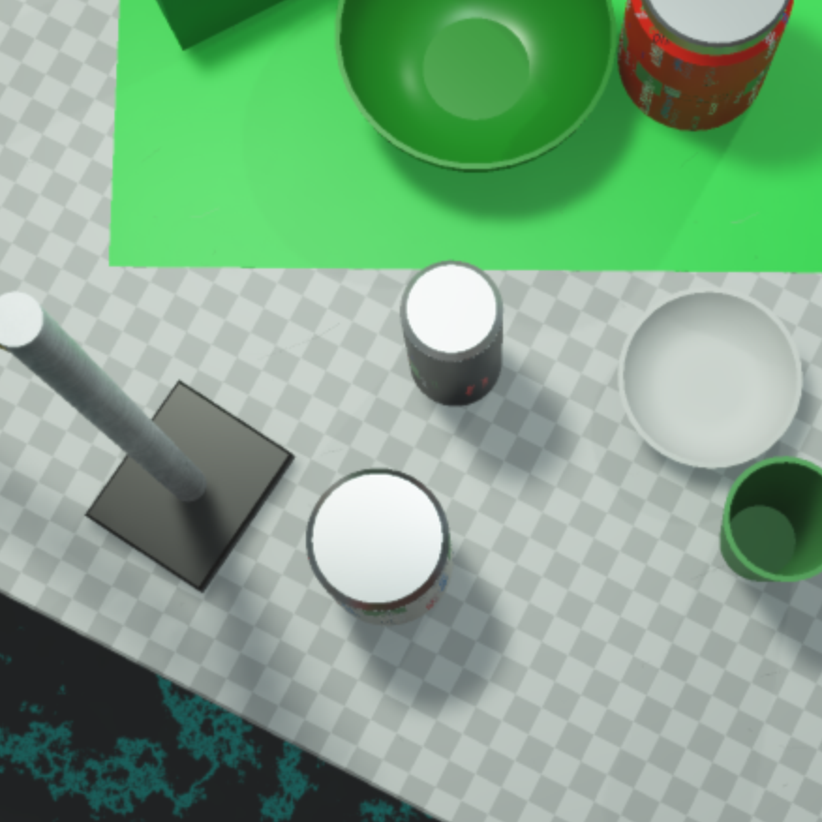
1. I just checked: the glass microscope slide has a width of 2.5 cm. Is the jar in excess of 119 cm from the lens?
Nope.
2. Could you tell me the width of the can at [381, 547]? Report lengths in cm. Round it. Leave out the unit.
7
